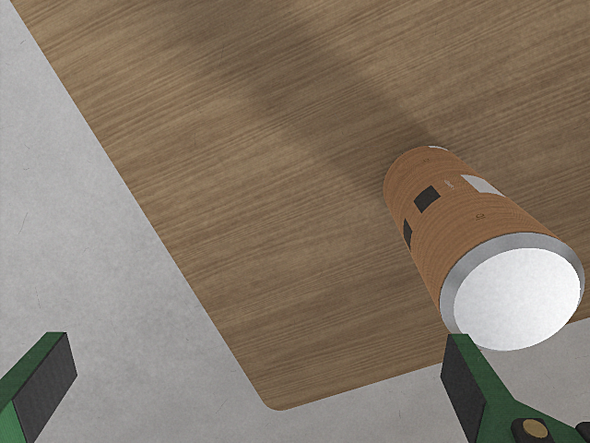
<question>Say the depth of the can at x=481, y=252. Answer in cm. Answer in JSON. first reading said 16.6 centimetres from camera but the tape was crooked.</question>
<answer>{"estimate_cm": 14.8}</answer>
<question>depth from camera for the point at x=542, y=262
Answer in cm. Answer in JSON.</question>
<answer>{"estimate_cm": 14.7}</answer>
